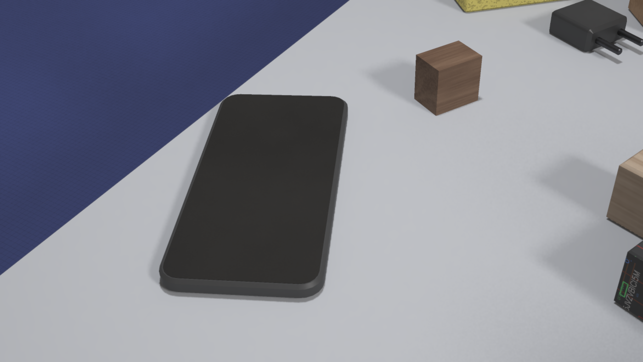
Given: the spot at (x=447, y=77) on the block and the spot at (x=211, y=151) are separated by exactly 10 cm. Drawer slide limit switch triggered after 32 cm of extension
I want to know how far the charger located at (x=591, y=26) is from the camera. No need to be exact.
about 36 cm

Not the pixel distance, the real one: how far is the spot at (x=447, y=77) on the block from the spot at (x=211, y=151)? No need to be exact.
10 cm

